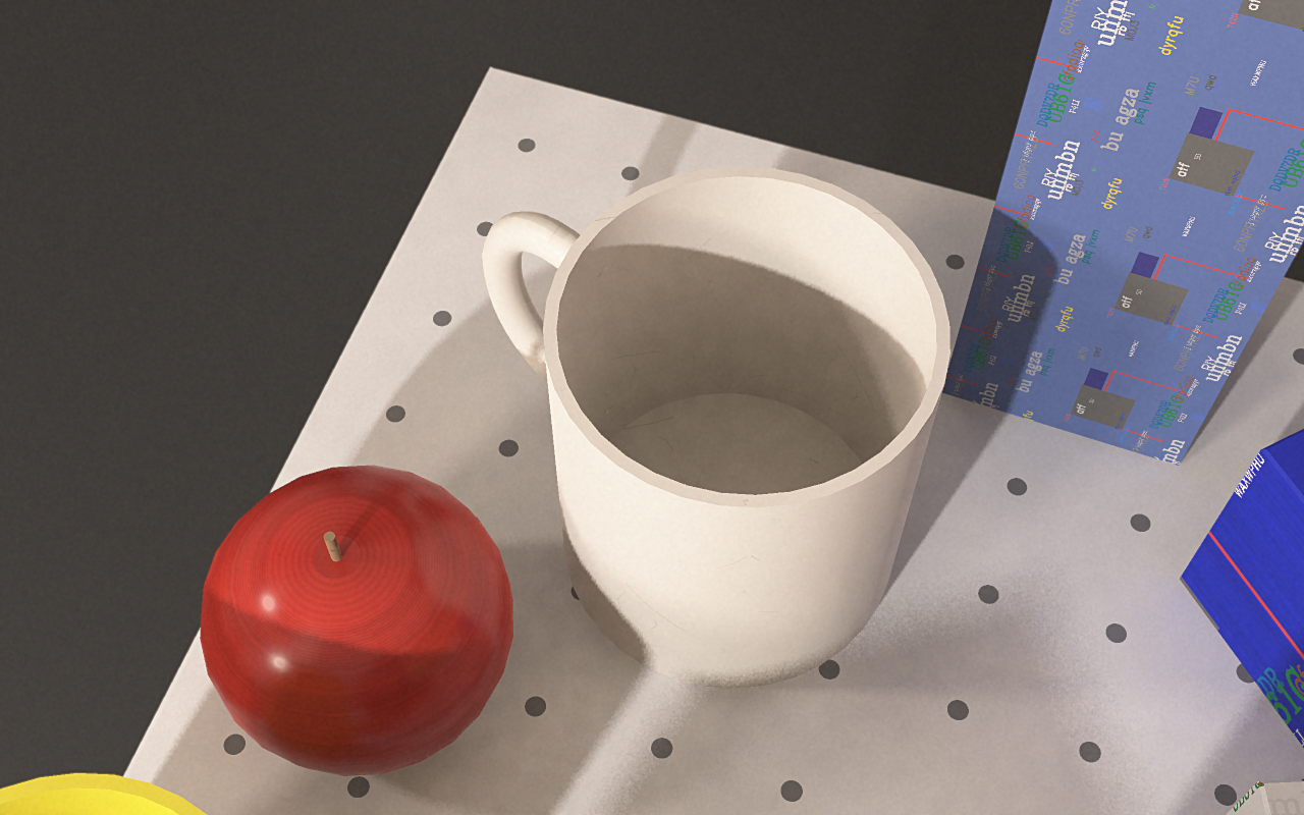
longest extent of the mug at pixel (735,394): 5 in
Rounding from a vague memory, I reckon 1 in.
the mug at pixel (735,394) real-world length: 5 in
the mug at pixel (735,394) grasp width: 4 in
